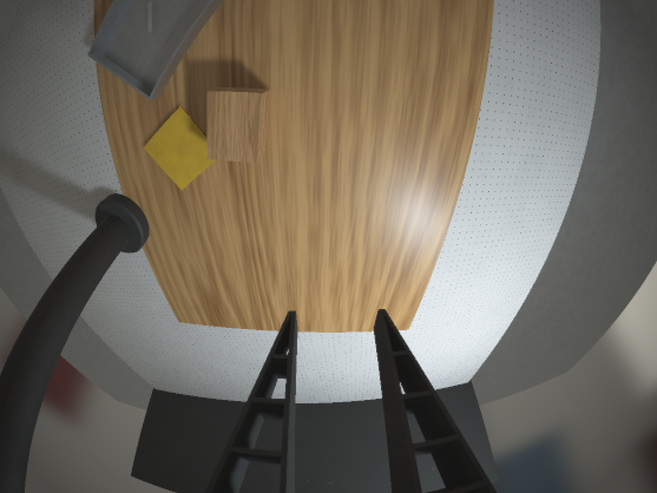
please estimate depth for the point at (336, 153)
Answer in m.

0.27 m

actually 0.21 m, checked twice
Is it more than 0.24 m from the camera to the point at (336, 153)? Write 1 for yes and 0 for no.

0

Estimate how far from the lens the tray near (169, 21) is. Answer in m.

0.13 m

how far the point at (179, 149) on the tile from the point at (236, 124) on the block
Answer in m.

0.07 m

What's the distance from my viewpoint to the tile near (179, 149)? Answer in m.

0.2 m

